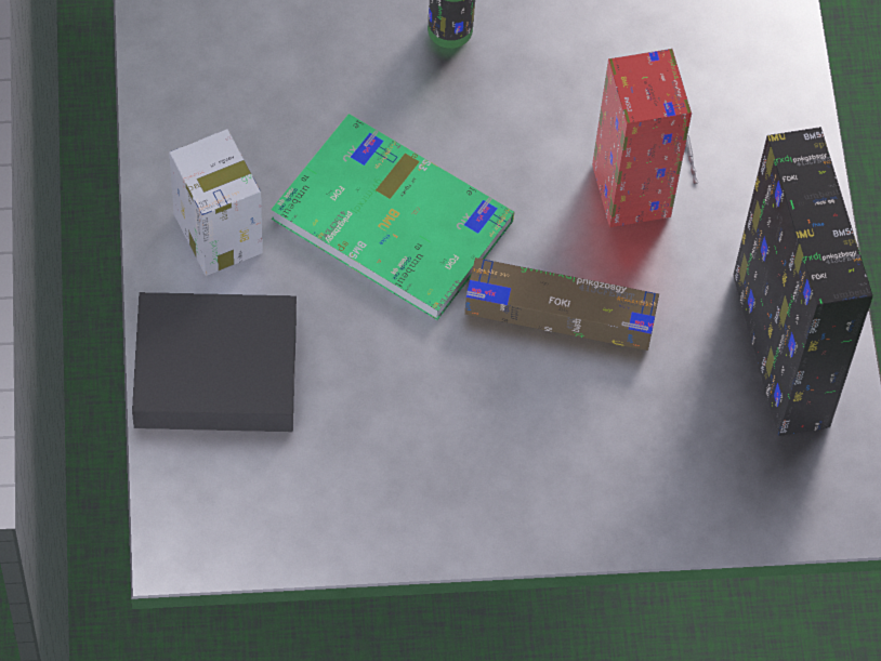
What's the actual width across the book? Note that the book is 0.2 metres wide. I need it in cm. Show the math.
True size = 20.0 cm (given)
Answer: 20.0 cm
